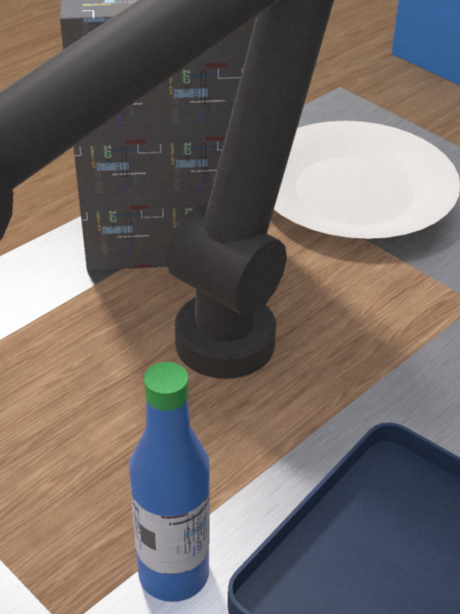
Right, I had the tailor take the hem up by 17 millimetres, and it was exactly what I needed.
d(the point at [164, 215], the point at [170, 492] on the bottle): 434 millimetres.
